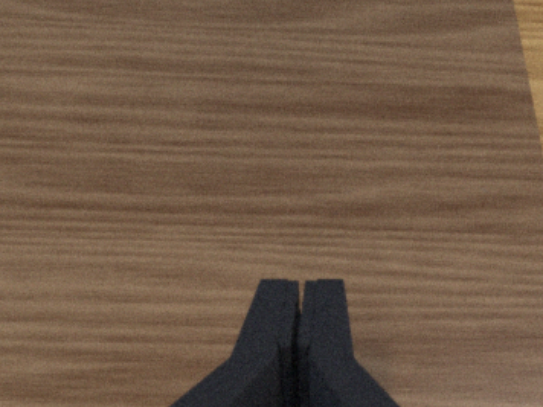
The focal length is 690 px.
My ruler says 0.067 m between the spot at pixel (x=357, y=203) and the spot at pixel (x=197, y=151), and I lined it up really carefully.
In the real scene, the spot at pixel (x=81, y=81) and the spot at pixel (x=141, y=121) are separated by 0.032 m, point to point.
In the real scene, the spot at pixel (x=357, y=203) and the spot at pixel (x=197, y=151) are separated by 0.067 m, point to point.
